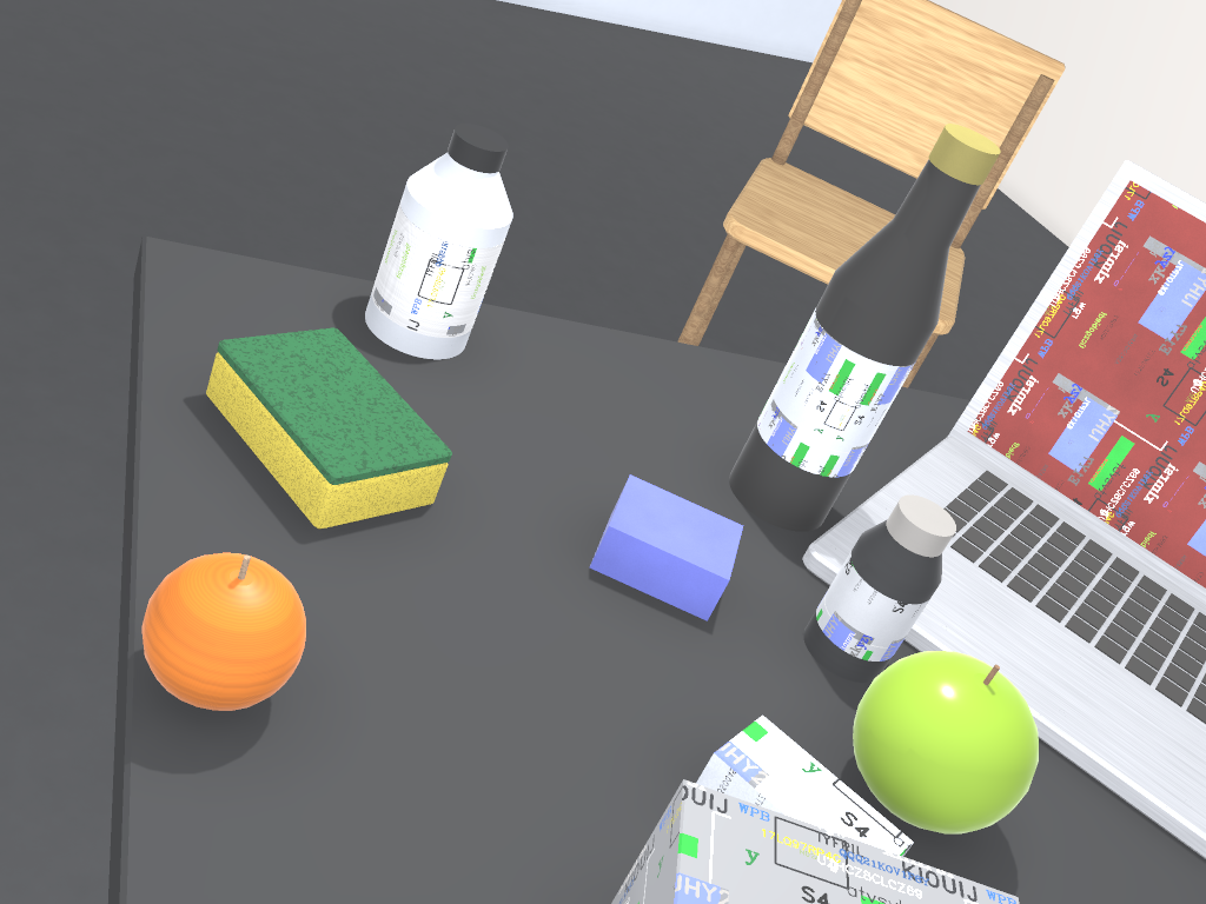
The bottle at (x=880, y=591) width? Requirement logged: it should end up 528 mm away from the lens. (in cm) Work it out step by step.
Depth ~ 68.4 cm
Endpoints: (844, 563), (921, 611)
Span in the image = sqrt((921 - 844)**2 + (611 - 563)**2) = 91 px
Focal length ~ 1420 px
True span = depth * span in the image / focal length = 68.4 * 91 / 1420 = 4.4 cm
